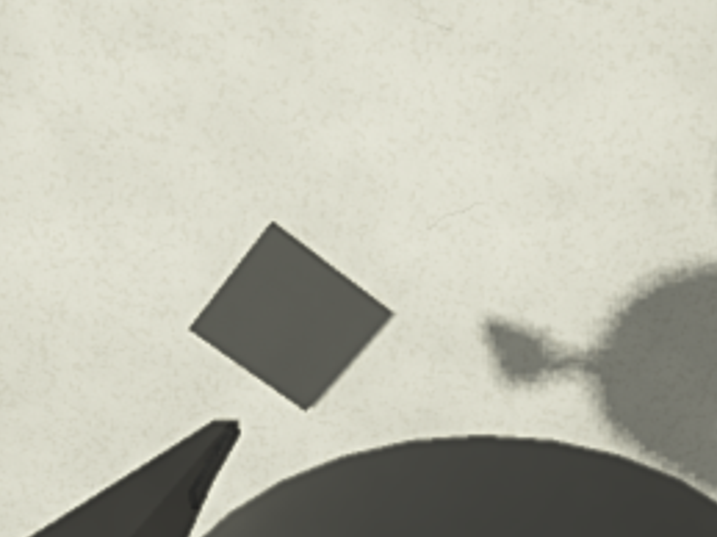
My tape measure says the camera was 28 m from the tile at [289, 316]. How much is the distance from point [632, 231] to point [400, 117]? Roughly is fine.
Looks like 10 cm.
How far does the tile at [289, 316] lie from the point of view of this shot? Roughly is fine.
I think there's been a mix-up: it looks like 28 cm, not 28 m.
